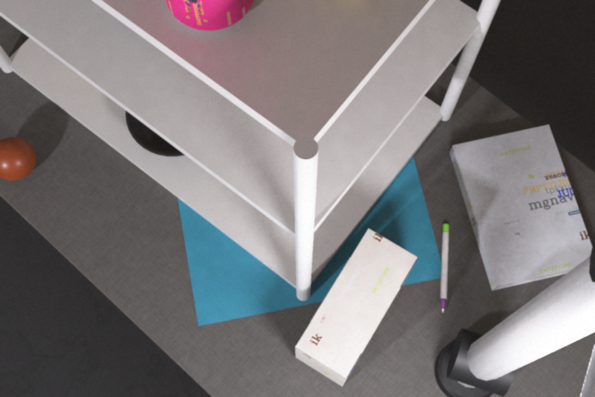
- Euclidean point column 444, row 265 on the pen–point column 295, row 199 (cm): 42.7
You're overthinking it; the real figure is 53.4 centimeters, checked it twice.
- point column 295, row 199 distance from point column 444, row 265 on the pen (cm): 53.4
